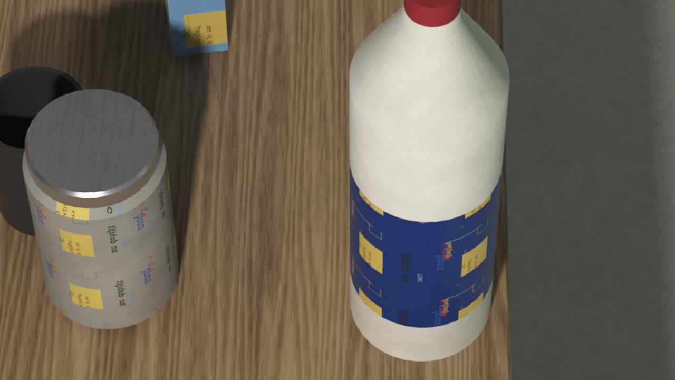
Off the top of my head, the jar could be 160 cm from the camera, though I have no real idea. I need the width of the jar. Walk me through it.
Distance ≈ 144.9 cm
Edges: (32, 220), (170, 197)
Apparent size = √((170 - 32)² + (220 - 197)²) = 140 px
Focal length ≈ 2440 px
Actual size = distance × apparent size / focal length = 144.9 × 140 / 2440 = 8.3 cm
